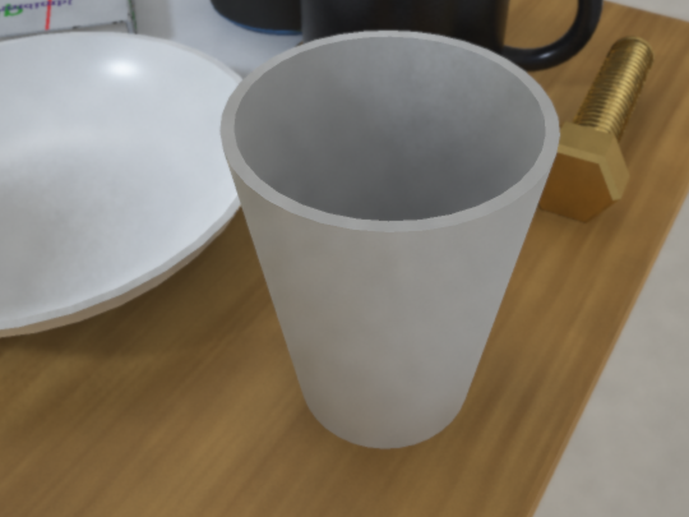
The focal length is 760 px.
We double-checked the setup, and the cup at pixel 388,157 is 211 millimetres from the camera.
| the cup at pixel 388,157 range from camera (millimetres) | 211 |
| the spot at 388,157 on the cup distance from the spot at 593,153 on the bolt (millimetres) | 87 |
